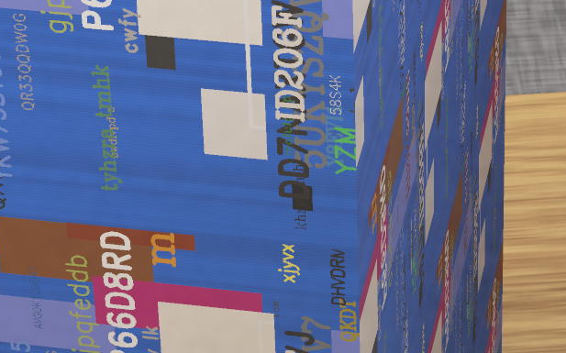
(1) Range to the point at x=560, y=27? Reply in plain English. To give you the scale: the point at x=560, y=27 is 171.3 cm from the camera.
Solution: It's 171.3 cm.
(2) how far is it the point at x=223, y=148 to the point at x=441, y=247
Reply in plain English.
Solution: Straight line: 9.1 cm.
